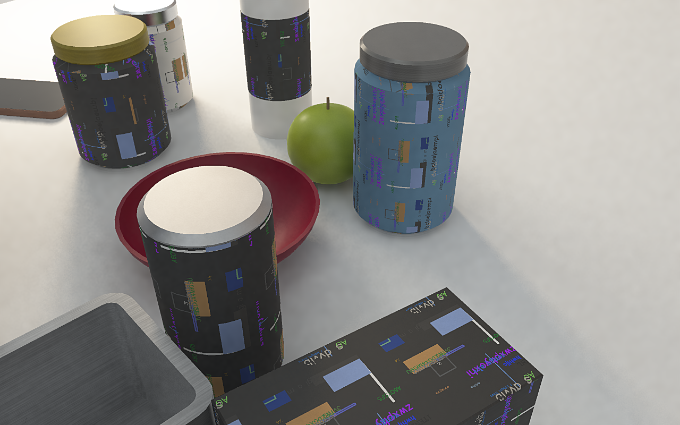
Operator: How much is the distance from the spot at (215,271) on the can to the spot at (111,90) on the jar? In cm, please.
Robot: Roughly 27.4 cm
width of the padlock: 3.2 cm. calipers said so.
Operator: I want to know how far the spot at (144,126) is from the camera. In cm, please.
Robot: Roughly 53.9 cm
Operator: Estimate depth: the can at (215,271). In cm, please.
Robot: Roughly 29.8 cm
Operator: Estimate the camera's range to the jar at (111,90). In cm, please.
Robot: Roughly 50.7 cm
